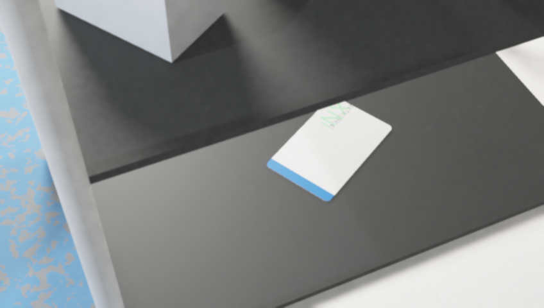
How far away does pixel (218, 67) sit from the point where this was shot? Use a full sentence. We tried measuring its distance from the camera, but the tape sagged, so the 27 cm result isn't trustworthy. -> In camera coordinates, pixel (218, 67) has a depth of 36.5 cm.
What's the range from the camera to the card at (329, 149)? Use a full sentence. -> The range from the camera to the card at (329, 149) is 56.5 cm.
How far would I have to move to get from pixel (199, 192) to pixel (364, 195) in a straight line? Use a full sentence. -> The direct distance between pixel (199, 192) and pixel (364, 195) works out to 11.4 cm.
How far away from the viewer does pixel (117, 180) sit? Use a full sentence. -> Pixel (117, 180) is at a depth of 54.6 cm.
